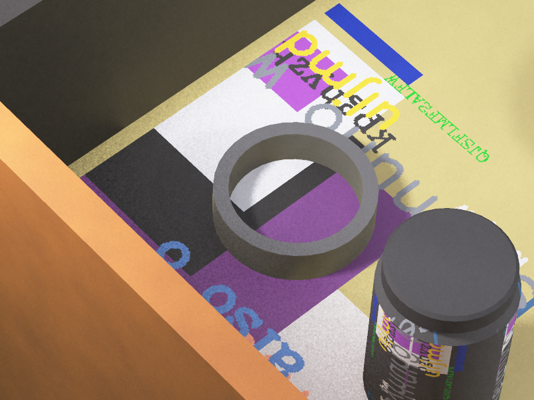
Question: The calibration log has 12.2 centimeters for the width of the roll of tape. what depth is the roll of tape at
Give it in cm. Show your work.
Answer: Real span = 12.2 cm (your figure)
Opposite edges: (213, 201), (377, 201)
Span in pixels = 377 − 213 = 164 px
Focal length ≈ 2370 px
Depth = focal length × real span / span in pixels = 2370 × 12.2 / 164 = 176.3 cm
